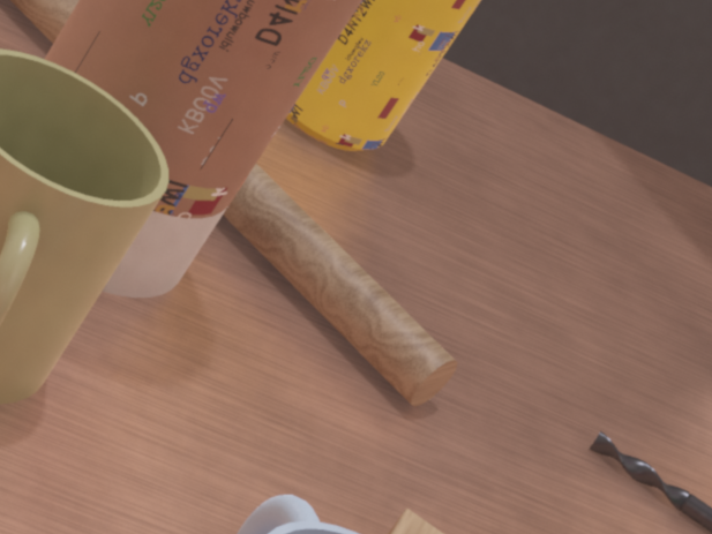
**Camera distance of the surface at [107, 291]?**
0.944 m

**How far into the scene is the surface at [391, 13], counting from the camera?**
1.108 m

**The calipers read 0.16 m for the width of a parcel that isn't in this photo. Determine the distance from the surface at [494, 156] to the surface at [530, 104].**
0.087 m

